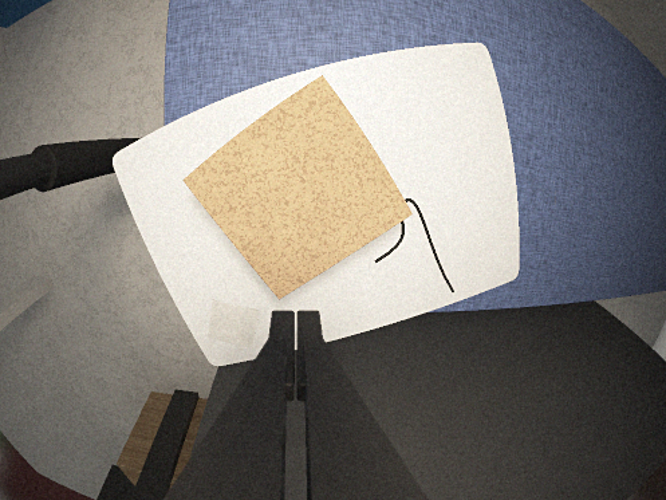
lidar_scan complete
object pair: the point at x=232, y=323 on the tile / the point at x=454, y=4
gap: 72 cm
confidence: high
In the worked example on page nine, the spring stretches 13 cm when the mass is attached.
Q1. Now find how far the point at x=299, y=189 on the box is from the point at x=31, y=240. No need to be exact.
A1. About 181 cm.

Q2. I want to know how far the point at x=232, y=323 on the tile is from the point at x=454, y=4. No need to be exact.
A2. 72 cm.

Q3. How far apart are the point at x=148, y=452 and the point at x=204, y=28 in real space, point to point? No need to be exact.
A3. About 177 cm.

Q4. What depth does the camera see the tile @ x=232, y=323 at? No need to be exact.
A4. About 52 cm.

